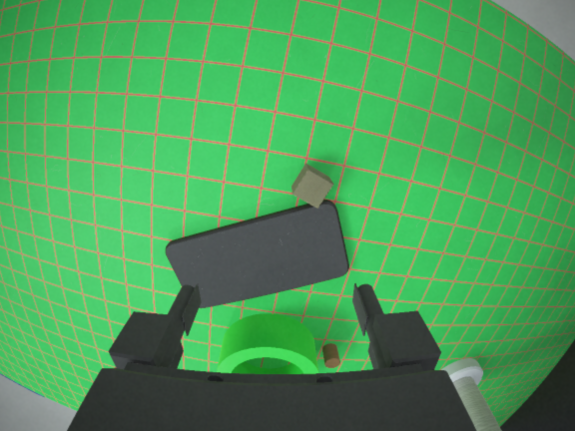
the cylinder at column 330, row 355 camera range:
297 millimetres
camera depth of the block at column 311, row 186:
223 millimetres
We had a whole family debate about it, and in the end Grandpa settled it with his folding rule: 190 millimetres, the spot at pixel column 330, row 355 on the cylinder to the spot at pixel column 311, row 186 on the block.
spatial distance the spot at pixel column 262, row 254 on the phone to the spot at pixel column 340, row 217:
76 millimetres
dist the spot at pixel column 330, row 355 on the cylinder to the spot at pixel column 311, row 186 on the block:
190 millimetres
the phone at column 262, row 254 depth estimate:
261 millimetres
